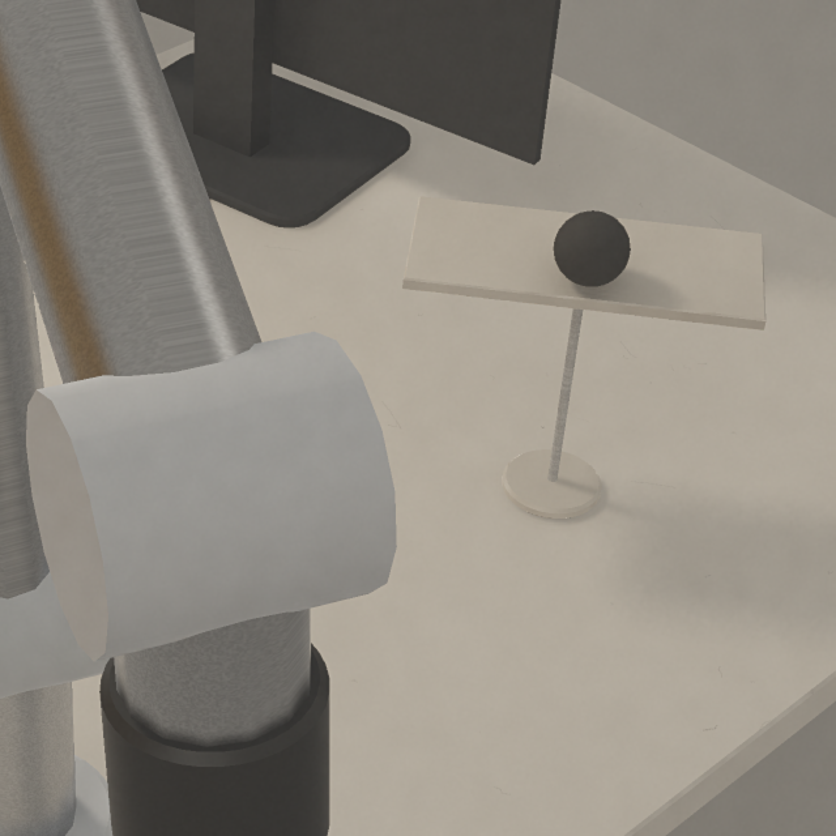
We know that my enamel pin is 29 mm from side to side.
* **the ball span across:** 42 mm
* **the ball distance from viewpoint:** 1185 mm
